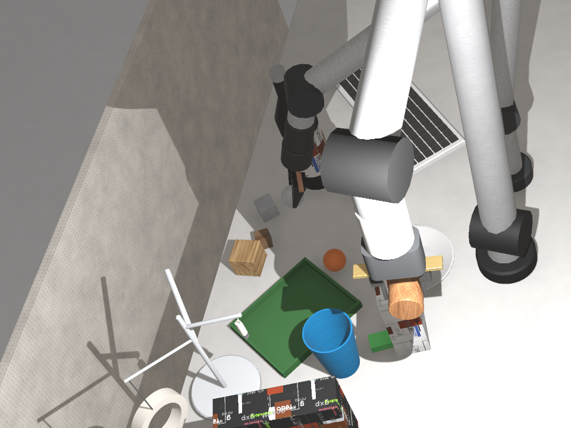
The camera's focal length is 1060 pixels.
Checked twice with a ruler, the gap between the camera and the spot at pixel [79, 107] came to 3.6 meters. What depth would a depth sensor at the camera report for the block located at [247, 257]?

about 2 meters

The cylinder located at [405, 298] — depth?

about 1.43 meters

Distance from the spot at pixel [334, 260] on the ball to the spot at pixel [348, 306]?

about 0.09 meters

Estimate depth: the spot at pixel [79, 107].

3.6 meters

